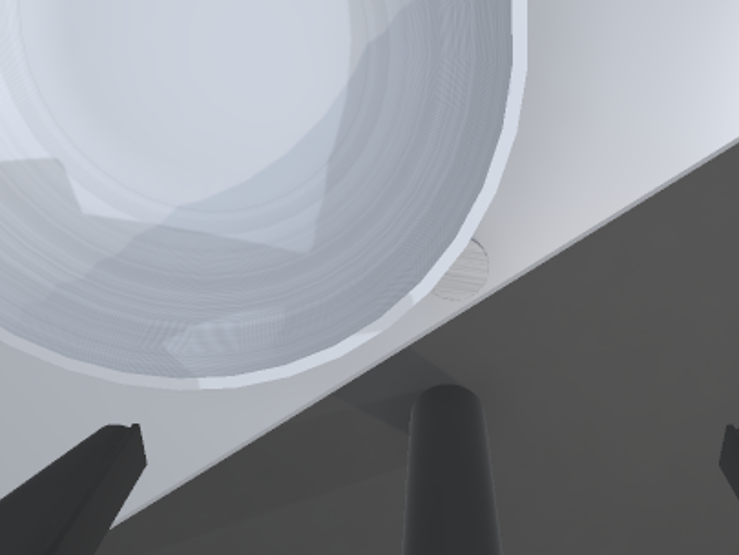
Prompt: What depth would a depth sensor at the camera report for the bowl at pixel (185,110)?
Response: 7.5 inches

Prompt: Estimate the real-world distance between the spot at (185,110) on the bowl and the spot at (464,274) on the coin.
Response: 3.2 inches

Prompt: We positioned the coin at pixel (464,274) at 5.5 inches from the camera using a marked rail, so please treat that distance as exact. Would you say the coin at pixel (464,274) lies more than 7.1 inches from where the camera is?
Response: no

